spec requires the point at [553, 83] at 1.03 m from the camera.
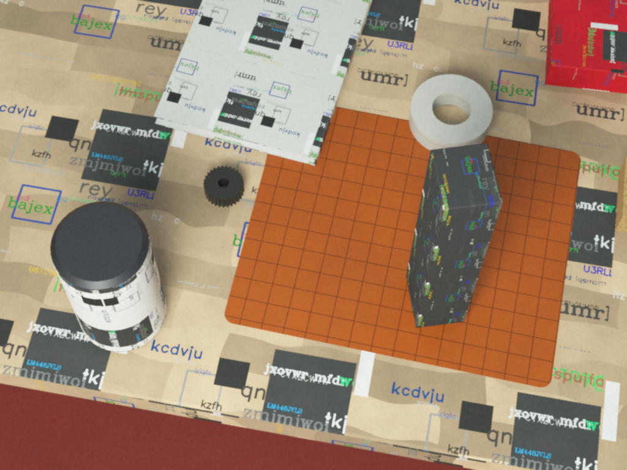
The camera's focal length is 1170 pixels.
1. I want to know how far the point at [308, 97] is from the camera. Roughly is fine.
The point at [308, 97] sits about 0.96 m away.
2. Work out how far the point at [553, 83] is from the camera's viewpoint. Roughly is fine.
The depth is 0.98 m.
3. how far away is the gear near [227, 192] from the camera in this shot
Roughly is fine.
The gear near [227, 192] sits about 0.92 m away.
